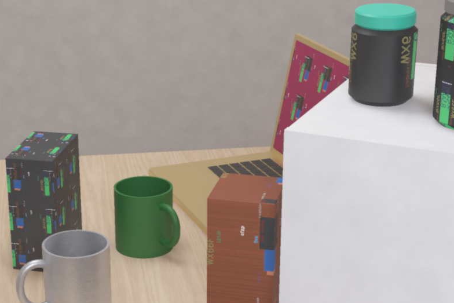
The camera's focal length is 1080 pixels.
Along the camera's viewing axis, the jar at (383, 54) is 108.3cm out.
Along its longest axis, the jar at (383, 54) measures 10.4cm.
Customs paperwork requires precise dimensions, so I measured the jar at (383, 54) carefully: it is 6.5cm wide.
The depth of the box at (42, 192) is 141.8cm.
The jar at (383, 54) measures 6.5cm across.
